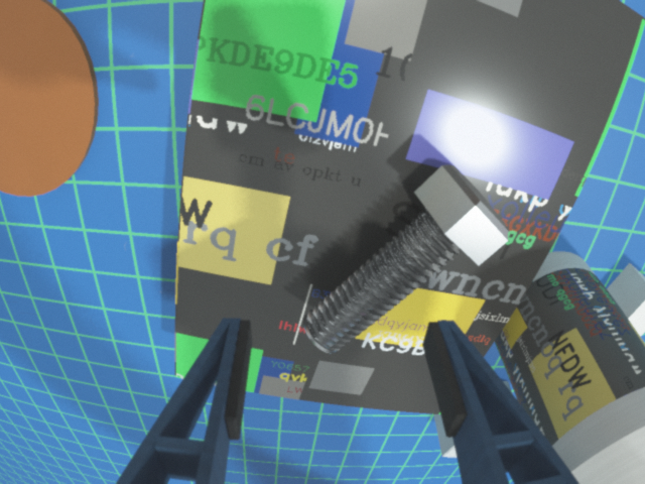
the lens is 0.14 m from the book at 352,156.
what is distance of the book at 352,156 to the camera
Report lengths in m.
0.14 m

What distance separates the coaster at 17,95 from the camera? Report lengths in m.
About 0.14 m

